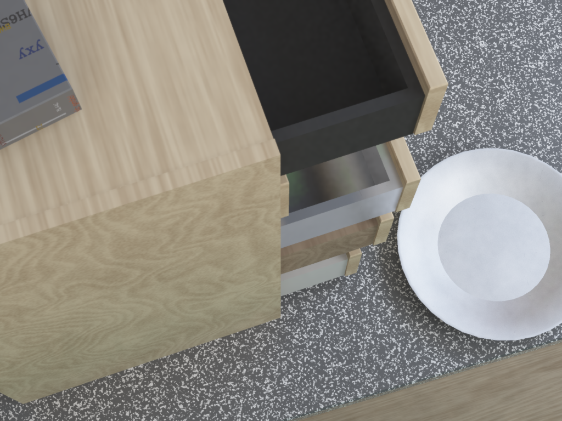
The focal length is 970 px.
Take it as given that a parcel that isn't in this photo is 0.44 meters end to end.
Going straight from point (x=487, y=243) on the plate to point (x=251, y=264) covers 0.33 meters.
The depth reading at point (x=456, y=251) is 0.96 meters.
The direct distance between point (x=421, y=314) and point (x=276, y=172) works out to 0.43 meters.
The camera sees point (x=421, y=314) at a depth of 0.95 meters.
